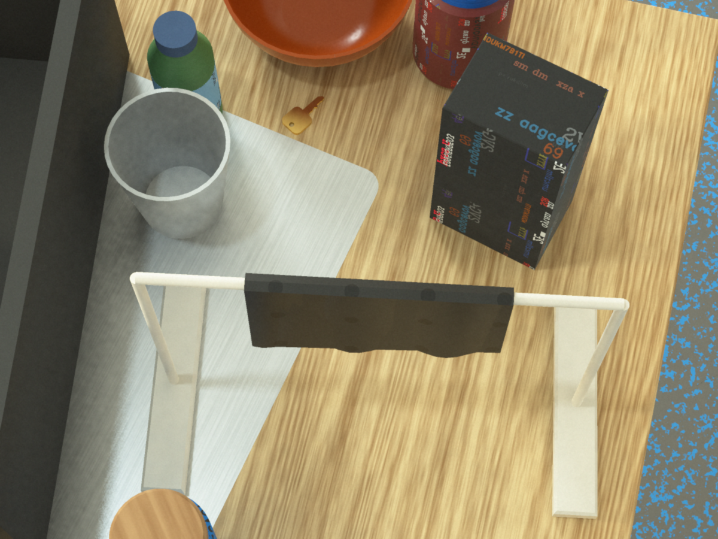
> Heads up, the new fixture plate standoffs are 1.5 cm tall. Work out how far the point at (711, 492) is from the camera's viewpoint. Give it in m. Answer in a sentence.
The distance from the camera to the point at (711, 492) is 1.689 m.
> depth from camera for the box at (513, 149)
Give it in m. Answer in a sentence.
The distance between the lens and the box at (513, 149) is 0.955 m.
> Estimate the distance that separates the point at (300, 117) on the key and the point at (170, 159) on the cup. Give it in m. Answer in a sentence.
The distance from the point at (300, 117) on the key to the point at (170, 159) on the cup is 0.106 m.
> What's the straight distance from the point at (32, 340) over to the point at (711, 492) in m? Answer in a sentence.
The distance from the point at (32, 340) to the point at (711, 492) is 0.984 m.
